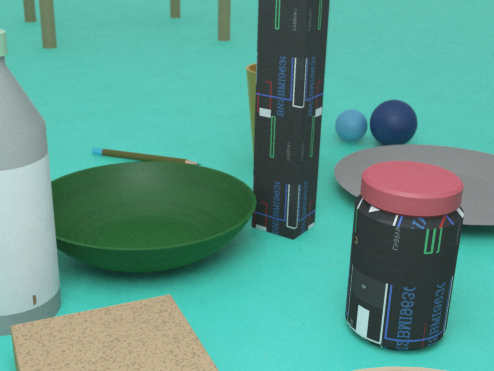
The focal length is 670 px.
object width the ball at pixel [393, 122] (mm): 55
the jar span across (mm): 64
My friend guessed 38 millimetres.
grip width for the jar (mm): 64
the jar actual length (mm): 119
